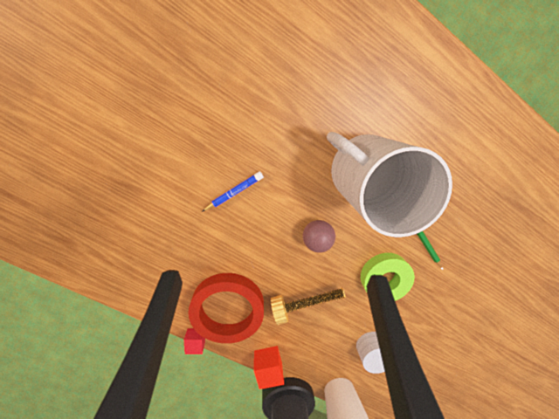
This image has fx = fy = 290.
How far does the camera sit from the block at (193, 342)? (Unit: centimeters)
42.5

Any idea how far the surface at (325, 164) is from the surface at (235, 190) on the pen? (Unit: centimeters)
11.9

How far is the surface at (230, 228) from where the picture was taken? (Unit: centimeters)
39.5

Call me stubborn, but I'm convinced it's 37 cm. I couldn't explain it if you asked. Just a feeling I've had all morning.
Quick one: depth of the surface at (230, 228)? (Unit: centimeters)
39.5

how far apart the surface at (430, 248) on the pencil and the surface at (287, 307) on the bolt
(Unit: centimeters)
21.8

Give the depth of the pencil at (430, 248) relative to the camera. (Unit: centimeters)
41.6

